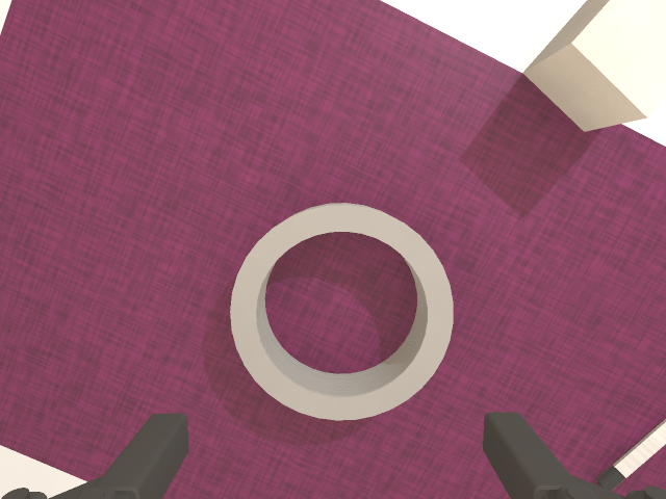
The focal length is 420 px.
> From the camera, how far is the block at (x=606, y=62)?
about 0.15 metres
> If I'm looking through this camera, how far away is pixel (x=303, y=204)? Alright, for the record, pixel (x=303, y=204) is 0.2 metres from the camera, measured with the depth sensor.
0.2 metres
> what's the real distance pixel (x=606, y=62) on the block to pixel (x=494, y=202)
about 0.07 metres
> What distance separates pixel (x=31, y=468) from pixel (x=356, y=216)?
about 0.22 metres
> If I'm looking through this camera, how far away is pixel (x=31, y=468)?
about 0.22 metres
